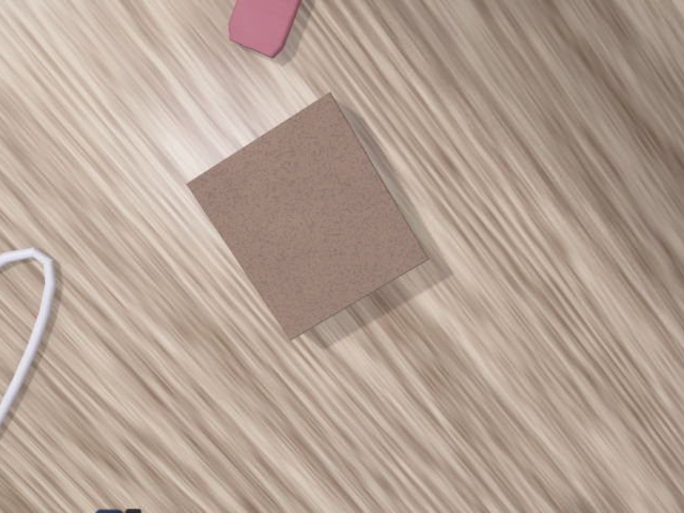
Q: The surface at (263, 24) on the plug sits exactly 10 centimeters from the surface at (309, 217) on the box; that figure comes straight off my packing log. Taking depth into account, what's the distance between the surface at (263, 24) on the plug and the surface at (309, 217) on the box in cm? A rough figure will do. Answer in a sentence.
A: The vector from the surface at (263, 24) on the plug to the surface at (309, 217) on the box has a length of 10 centimeters.
